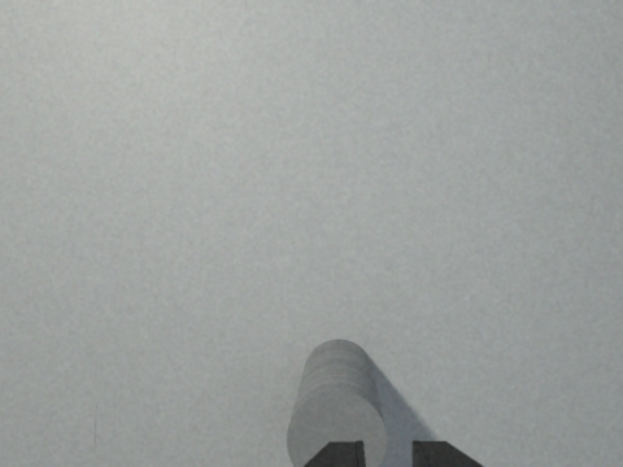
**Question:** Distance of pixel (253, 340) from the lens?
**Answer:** ~26.2 centimetres

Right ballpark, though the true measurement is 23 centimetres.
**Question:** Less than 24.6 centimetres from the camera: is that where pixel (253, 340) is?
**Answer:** yes

